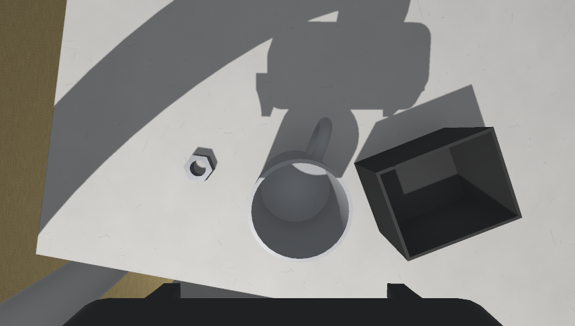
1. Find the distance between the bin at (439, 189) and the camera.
324 mm
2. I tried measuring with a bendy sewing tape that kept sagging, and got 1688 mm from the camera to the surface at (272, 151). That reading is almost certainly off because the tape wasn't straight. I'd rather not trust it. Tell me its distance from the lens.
321 mm
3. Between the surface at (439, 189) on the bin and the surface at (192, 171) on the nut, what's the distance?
262 mm
